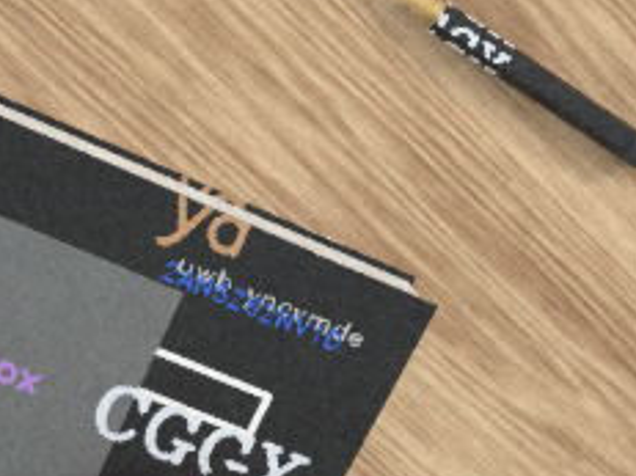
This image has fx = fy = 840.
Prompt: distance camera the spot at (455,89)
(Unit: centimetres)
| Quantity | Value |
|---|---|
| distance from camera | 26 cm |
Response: 26 cm

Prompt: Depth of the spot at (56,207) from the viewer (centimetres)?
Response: about 22.6 cm

